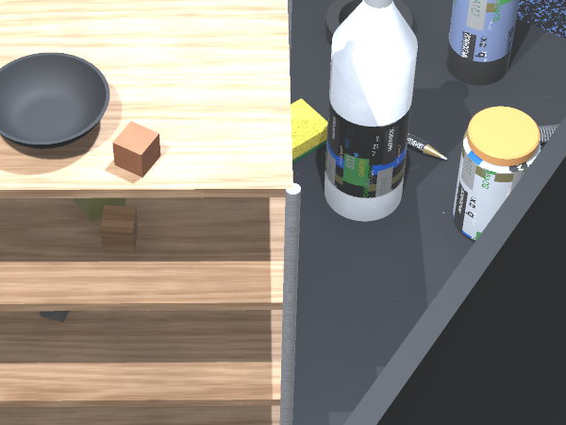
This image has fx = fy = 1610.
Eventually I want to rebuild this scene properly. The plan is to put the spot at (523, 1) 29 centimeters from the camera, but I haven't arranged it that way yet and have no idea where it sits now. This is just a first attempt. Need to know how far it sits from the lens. 342 centimeters
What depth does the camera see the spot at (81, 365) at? 148 centimeters
